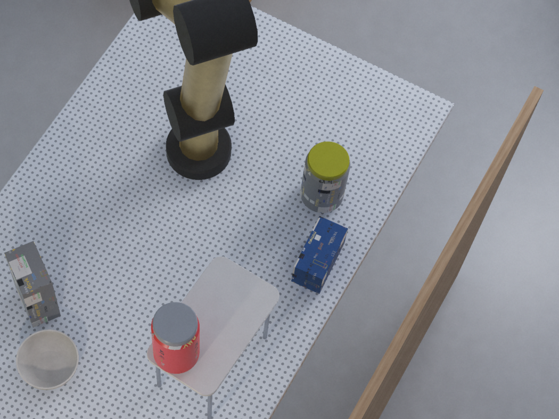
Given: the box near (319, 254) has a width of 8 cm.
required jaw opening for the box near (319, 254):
8 cm
